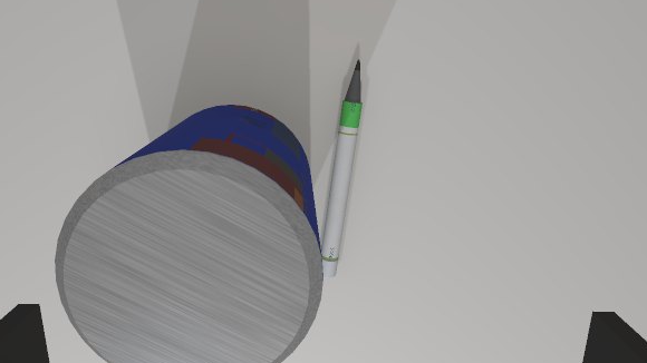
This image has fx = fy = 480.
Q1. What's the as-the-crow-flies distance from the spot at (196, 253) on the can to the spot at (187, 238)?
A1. About 0.005 m apart.

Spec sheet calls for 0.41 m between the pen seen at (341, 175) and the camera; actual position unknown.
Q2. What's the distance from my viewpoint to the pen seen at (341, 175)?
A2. Somewhere near 0.228 m.

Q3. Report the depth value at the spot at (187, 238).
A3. 0.125 m from the camera.

